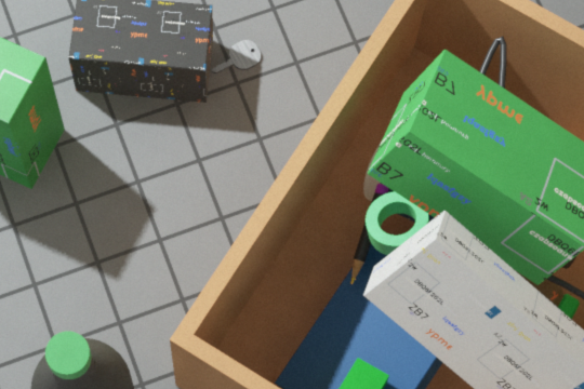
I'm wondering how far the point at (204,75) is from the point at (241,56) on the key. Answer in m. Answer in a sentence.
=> A straight line from the point at (241,56) on the key to the point at (204,75) would be 0.08 metres long.
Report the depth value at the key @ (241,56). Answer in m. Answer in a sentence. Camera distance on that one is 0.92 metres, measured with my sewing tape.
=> Along the camera's viewing axis, the key @ (241,56) is 0.92 metres out.
